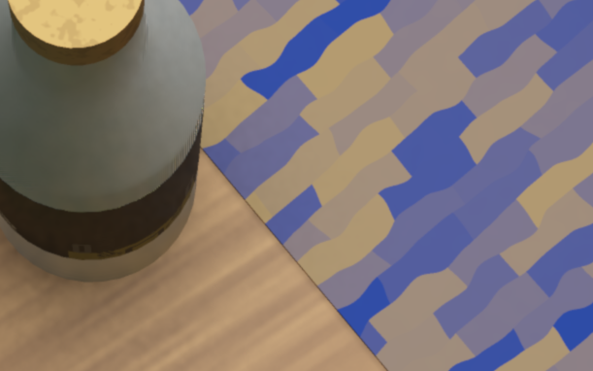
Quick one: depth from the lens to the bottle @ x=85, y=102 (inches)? 27.8 inches
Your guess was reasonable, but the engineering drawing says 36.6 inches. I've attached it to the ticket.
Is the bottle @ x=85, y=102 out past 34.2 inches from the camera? yes
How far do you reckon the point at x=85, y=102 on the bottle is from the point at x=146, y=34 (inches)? 1.1 inches
